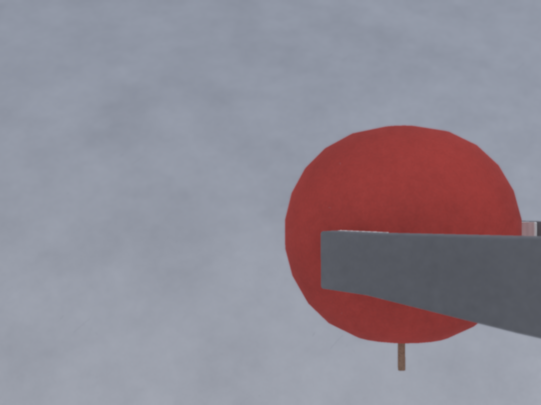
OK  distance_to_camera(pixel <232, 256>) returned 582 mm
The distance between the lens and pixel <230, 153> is 672 mm.
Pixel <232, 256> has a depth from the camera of 582 mm.
